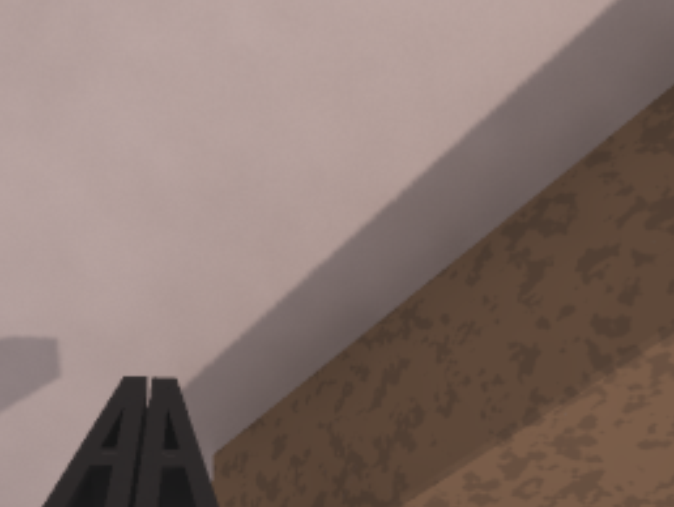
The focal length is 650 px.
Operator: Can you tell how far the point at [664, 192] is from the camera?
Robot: Around 119mm
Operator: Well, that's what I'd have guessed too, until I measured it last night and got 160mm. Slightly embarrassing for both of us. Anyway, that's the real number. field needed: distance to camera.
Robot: 160mm
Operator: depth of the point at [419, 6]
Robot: Around 155mm
